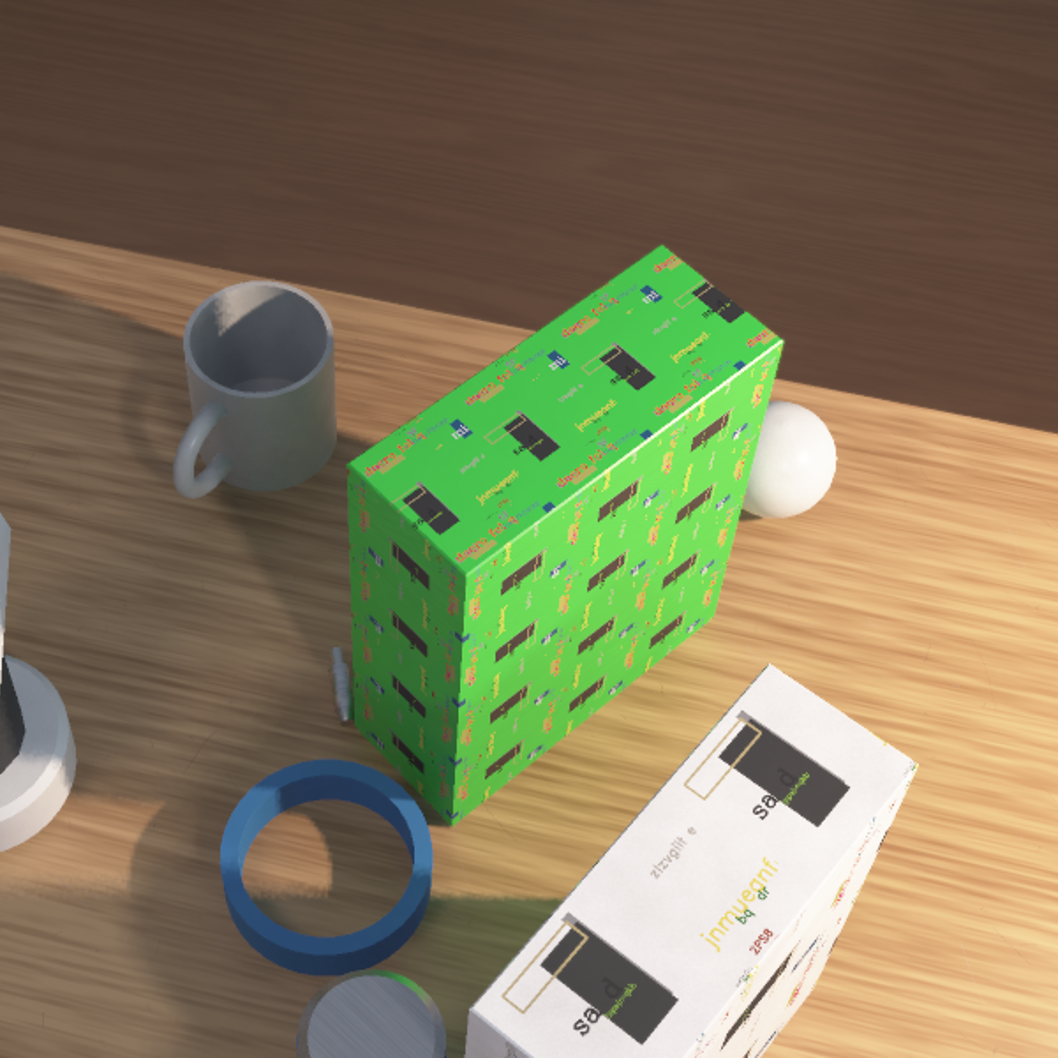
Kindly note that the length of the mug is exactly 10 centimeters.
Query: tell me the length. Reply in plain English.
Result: You said it's 10 centimeters.
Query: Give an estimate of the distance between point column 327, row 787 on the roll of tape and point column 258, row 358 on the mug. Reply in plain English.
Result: I get 23.8 centimeters.
